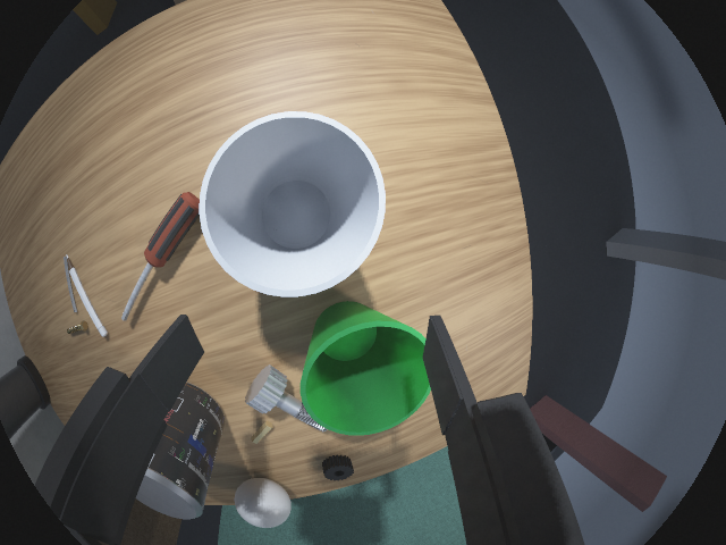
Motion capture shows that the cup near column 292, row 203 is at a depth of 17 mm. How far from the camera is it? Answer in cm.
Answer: That 17 mm doesn't fit this picture. I'd estimate 16.7 cm.
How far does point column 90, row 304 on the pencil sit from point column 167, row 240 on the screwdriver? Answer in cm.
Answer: 13.7 cm
